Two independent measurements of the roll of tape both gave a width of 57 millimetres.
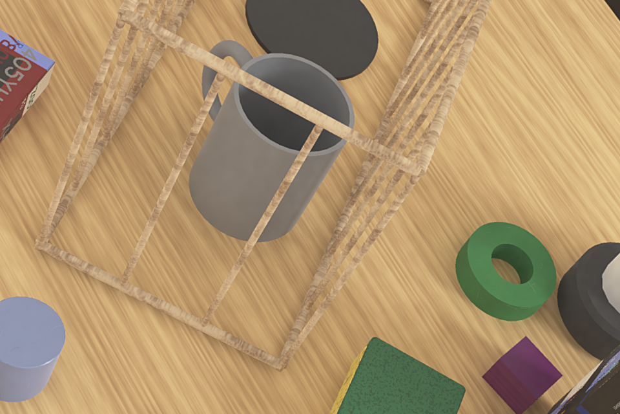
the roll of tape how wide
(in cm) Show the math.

Physical size = 5.7 cm (from the question)
So the width is 5.7 cm.
